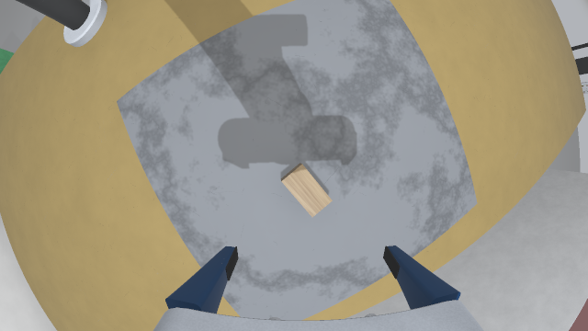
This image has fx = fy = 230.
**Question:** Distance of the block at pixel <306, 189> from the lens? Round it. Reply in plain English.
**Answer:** Looks like 24 cm.

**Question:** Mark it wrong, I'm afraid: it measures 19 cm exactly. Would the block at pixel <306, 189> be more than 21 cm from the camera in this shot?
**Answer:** No

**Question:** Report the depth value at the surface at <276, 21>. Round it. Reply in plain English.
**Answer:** 19 cm.

